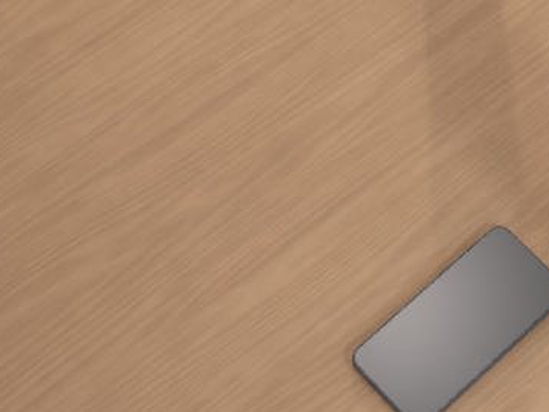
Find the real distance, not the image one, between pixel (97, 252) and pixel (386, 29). The distance is about 0.289 meters.
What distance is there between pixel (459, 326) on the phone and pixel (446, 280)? Roughly 0.036 meters.
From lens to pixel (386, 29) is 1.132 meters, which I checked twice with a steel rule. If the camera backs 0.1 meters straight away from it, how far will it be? Going by the figure you gave, it's 1.232 meters.
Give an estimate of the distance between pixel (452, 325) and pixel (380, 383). It comes to 0.068 meters.
